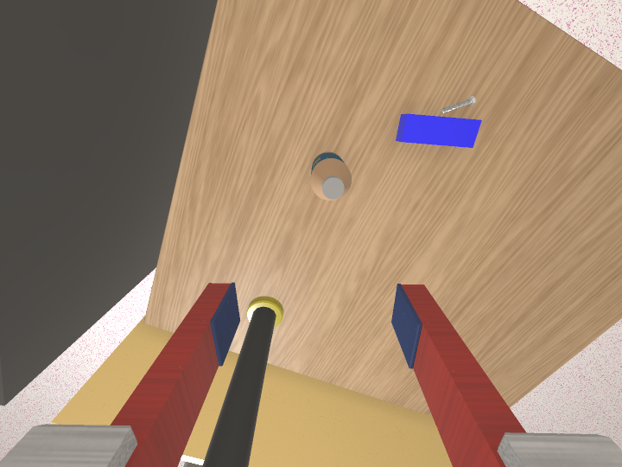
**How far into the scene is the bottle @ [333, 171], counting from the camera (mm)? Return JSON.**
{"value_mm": 356}

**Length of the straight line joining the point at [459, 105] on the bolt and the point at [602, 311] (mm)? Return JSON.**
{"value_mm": 650}

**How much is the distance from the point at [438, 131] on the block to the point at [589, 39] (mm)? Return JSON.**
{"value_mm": 1319}

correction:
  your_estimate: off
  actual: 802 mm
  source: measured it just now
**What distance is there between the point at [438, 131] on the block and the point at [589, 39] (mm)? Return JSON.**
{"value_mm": 802}

